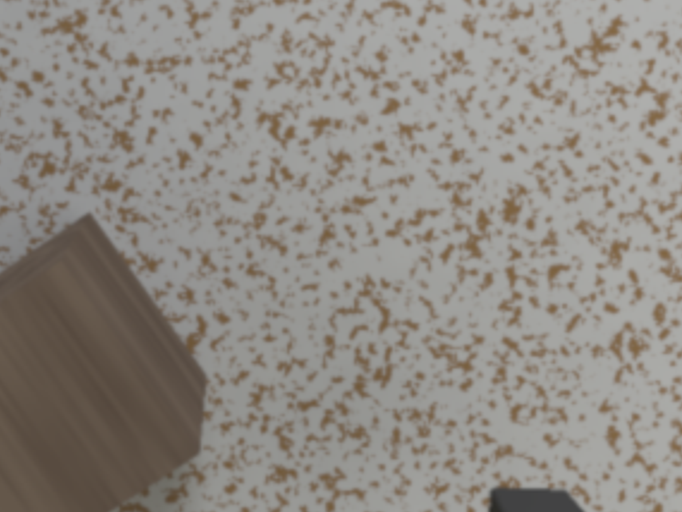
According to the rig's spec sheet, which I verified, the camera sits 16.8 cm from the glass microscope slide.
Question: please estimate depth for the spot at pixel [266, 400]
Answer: Looks like 19.8 cm.

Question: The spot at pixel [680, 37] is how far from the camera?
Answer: Its depth is about 18.9 cm.

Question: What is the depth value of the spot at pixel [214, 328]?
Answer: The camera is 19.5 cm from the spot at pixel [214, 328].

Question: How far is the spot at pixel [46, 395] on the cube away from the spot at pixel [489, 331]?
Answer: That's roughly 6.8 cm.

